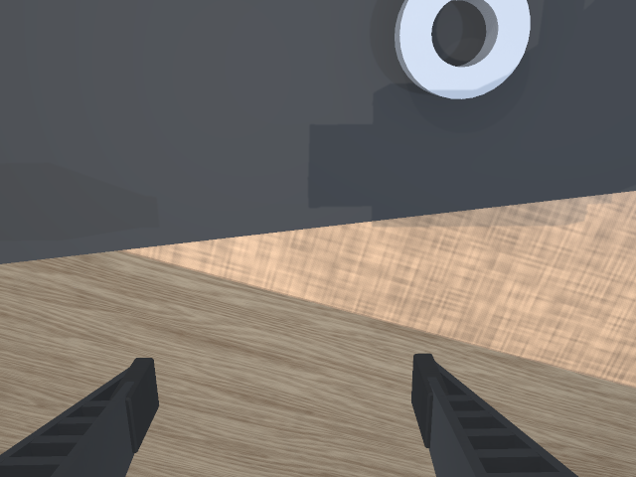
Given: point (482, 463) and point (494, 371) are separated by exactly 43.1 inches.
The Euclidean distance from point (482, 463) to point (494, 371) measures 43.1 inches.
